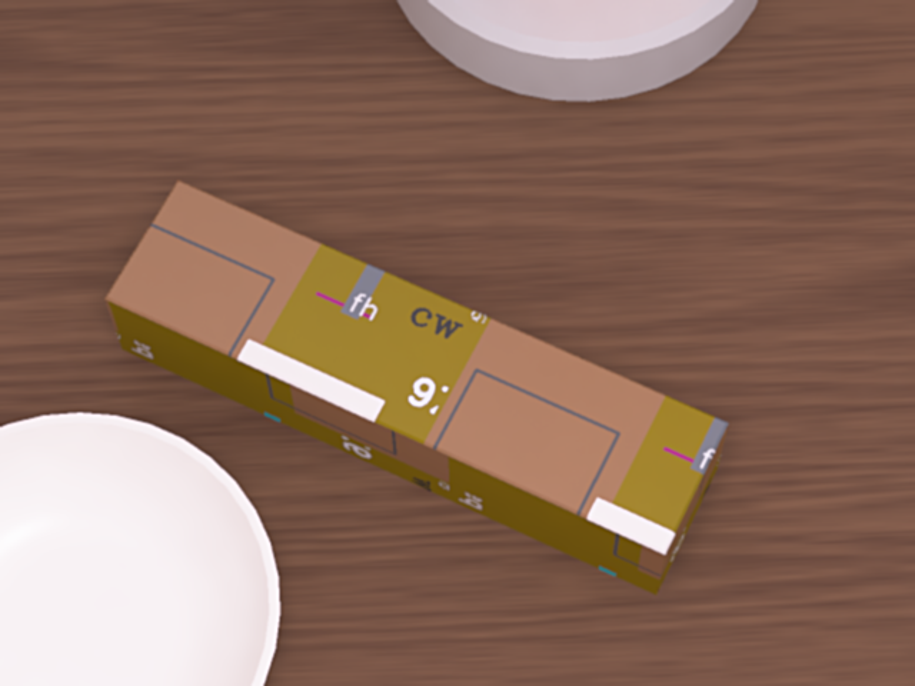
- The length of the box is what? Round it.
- Roughly 19 cm.
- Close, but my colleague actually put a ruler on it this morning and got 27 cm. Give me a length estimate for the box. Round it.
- 27 cm.
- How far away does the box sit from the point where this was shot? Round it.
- The camera is 98 cm from the box.
